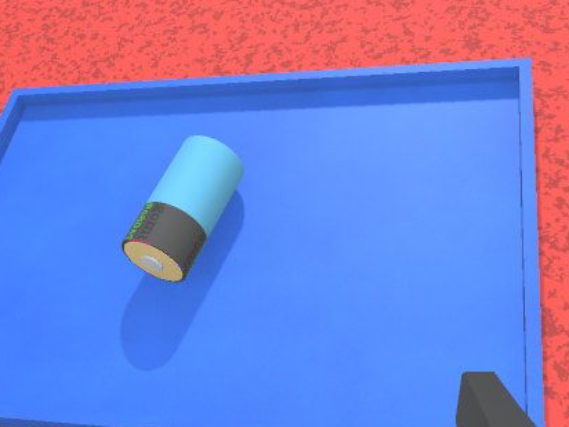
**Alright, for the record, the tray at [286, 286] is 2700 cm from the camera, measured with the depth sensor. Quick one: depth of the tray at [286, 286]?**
That 2700 cm doesn't fit this picture. I'd estimate 26.3 cm.

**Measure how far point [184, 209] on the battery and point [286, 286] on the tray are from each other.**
4.5 cm.

